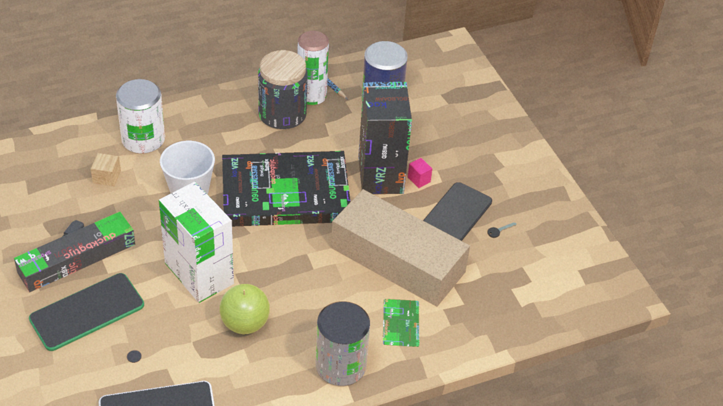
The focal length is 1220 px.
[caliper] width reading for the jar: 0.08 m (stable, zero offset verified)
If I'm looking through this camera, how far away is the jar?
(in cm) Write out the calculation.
Real span = 8.0 cm (from the question)
Edges: (258, 89), (306, 89)
Span in the image = 306 - 258 = 48 px
Depth = focal length * real span / span in the image = 1220 * 8.0 / 48 = 203.3 cm
